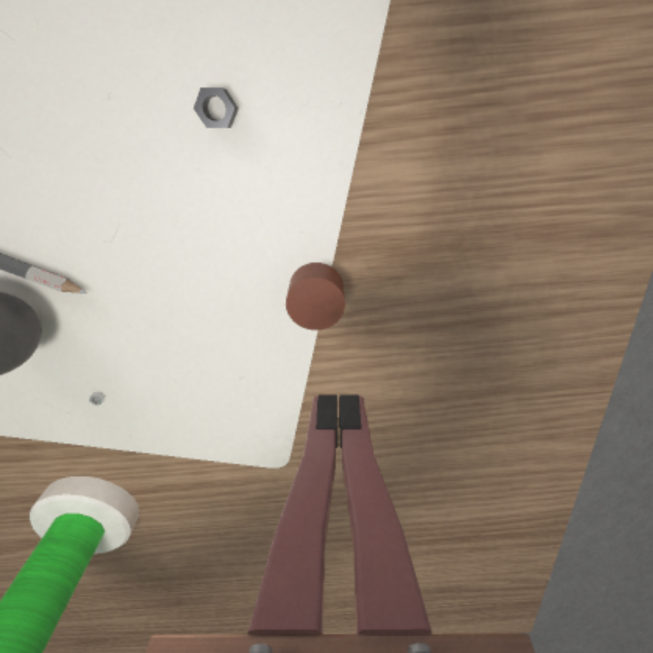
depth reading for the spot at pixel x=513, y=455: 34.4 cm.
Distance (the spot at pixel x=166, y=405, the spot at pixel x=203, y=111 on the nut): 22.8 cm.
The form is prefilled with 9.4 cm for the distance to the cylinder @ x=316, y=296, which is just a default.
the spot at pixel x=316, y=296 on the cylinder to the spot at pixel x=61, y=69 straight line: 18.4 cm.
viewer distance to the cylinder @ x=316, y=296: 22.5 cm.
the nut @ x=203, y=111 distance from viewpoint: 18.5 cm.
